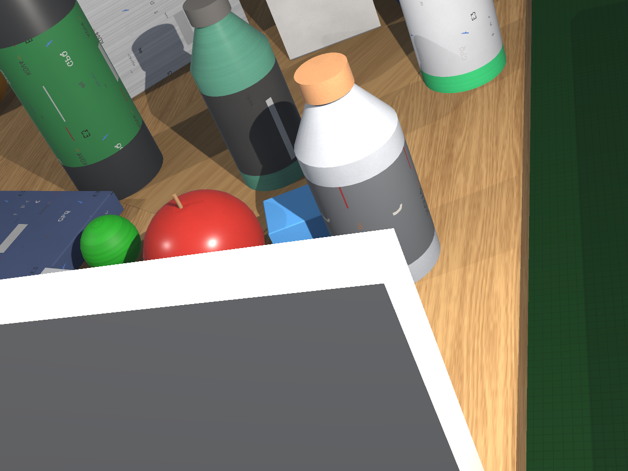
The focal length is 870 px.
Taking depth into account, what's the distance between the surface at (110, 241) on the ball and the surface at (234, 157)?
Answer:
11 centimetres.
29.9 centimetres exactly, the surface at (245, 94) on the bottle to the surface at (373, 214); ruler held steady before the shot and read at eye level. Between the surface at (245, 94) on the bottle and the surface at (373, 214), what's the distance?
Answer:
29.9 centimetres.
